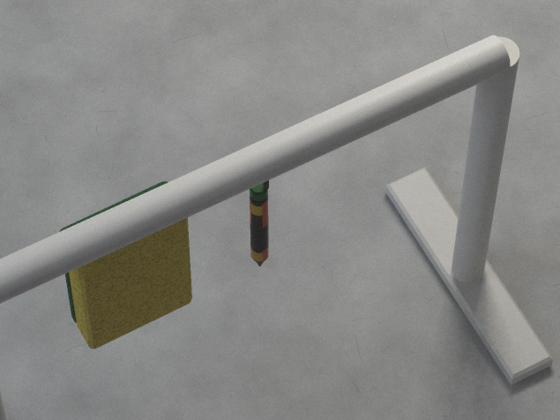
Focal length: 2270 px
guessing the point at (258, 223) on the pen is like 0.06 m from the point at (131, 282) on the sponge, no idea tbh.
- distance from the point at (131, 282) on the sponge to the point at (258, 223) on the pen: 0.08 m
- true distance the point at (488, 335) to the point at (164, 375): 0.21 m
